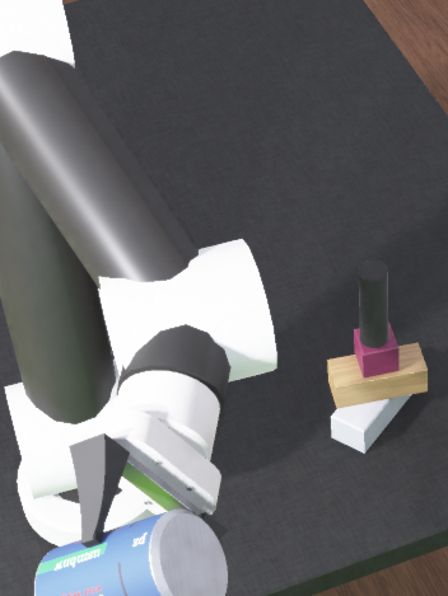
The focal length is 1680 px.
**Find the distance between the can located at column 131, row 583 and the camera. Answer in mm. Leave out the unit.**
1042

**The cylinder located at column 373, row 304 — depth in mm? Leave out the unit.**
1427

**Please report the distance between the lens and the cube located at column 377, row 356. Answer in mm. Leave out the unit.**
1470

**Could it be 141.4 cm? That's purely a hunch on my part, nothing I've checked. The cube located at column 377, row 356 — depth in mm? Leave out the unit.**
1470

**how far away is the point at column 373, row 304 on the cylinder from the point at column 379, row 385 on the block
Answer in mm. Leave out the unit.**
99

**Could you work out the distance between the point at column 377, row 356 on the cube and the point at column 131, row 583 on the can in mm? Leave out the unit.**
486

